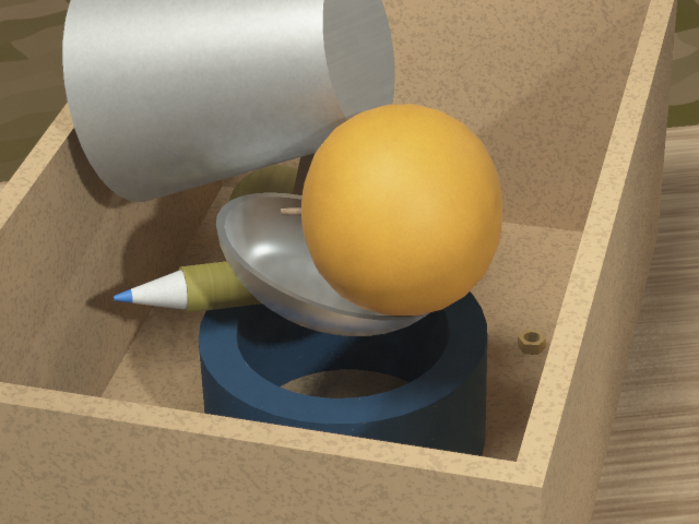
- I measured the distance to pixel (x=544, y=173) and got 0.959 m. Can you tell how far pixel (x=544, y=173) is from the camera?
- 0.959 m.
